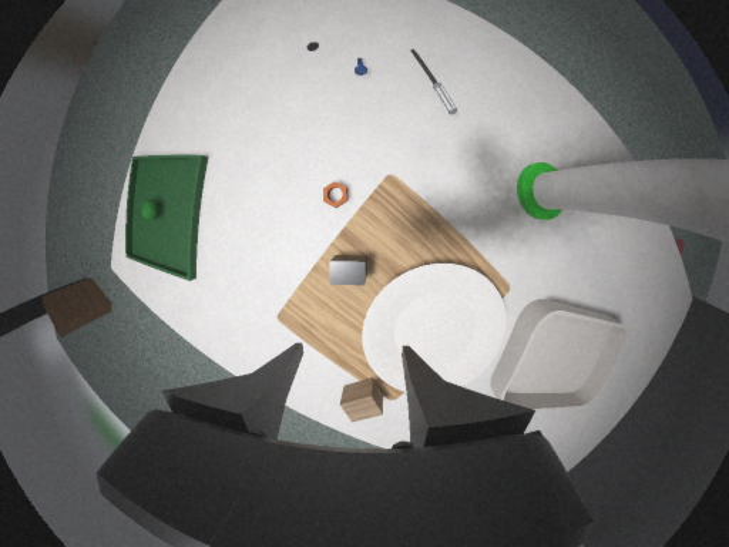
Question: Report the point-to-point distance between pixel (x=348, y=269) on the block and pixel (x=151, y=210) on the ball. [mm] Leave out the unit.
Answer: 383

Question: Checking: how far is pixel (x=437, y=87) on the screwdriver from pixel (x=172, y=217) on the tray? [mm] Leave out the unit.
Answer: 495

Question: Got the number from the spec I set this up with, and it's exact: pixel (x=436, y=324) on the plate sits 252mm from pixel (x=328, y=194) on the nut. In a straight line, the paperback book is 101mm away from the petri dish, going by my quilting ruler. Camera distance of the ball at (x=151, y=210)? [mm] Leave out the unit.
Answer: 333

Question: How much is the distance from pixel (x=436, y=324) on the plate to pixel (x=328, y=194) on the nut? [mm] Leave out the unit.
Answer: 252

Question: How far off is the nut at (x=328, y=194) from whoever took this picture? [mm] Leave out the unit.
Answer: 335

